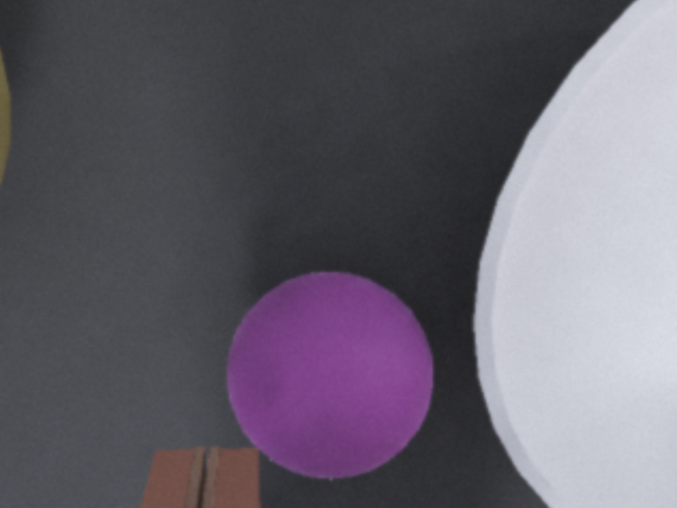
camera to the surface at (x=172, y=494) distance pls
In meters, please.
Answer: Maybe 0.097 metres.
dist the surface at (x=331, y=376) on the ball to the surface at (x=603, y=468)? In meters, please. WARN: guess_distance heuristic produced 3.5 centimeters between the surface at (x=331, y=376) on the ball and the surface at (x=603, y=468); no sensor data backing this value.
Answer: About 0.069 metres, straight-line.
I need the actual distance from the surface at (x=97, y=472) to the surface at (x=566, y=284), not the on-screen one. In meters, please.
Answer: It comes to 0.115 metres.
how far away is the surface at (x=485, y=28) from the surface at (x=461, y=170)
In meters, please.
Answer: Just about 0.026 metres.
